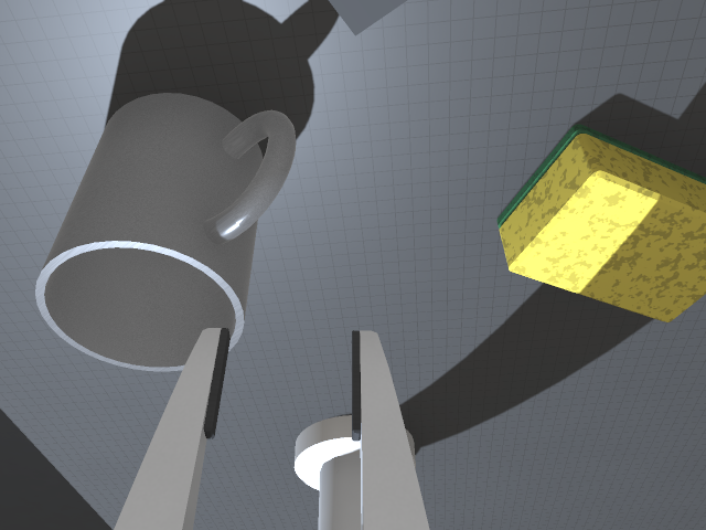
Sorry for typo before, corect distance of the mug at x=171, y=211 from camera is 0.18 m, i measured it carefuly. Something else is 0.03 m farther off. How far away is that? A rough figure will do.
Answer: 0.21 m
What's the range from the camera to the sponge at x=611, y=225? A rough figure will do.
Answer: 0.23 m
